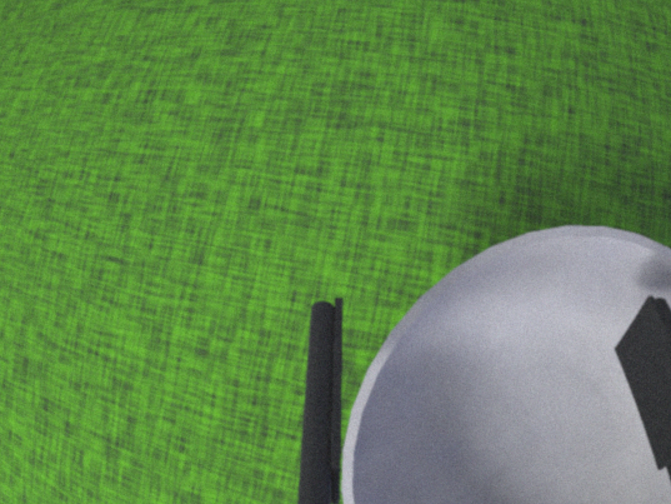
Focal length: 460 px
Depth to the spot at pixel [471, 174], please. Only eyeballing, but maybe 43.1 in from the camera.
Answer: 6.7 in.
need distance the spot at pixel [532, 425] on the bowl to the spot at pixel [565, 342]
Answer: 1.3 in.
